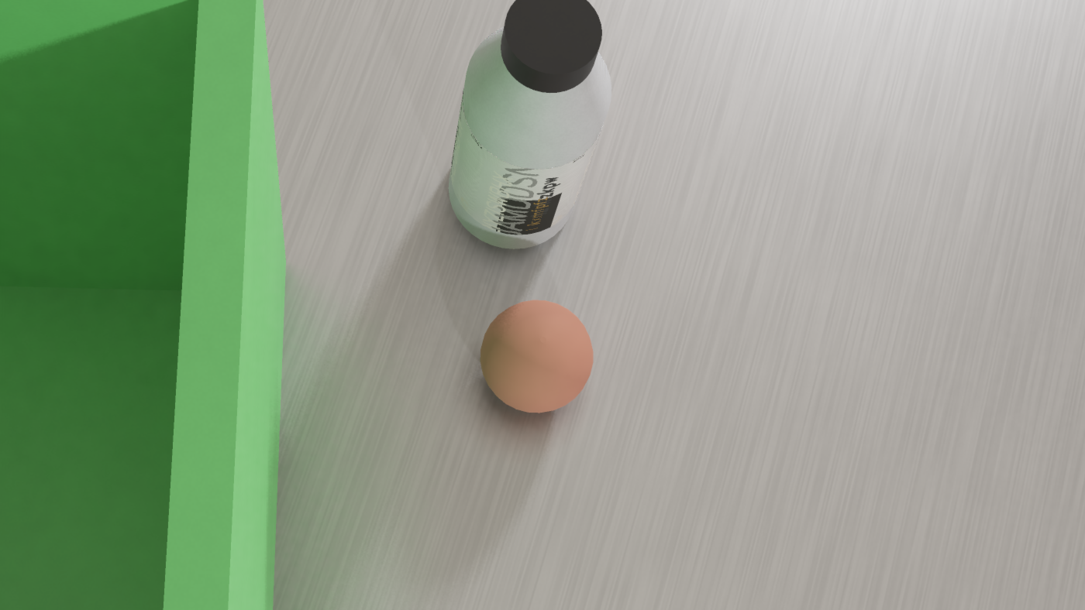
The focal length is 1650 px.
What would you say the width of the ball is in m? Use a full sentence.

The span of the ball from edge to edge is 0.039m.

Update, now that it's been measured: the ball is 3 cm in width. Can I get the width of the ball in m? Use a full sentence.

The true width of the ball is 0.03m.

